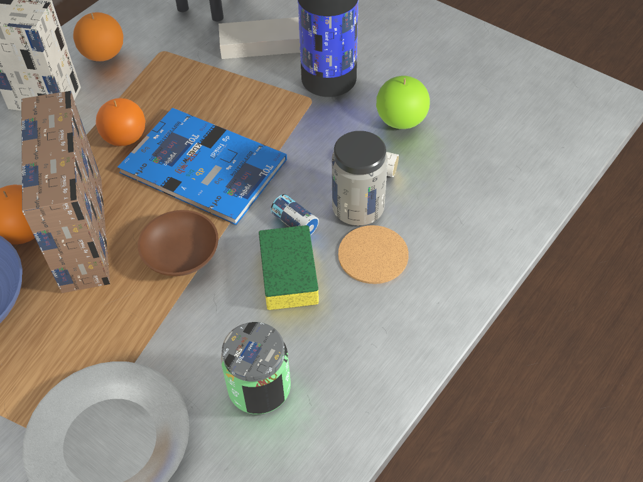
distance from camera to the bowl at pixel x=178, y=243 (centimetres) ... 113.4
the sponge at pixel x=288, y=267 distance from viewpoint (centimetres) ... 106.7
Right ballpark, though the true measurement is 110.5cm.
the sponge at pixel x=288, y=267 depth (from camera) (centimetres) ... 110.5
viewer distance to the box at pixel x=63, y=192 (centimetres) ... 100.4
